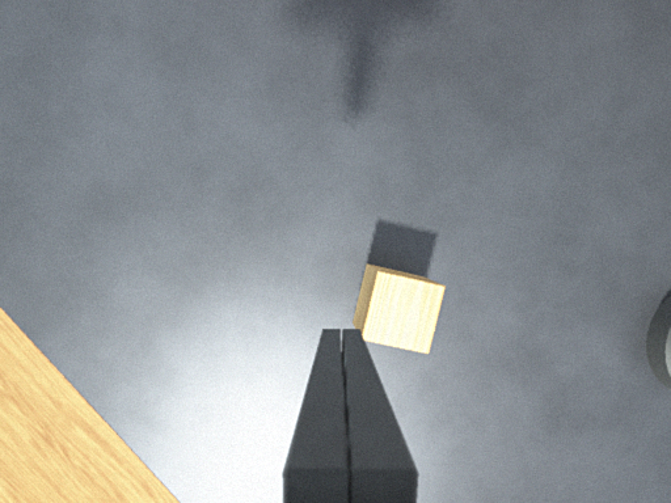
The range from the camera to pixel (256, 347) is 294 mm.
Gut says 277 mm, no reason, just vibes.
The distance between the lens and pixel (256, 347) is 294 mm.
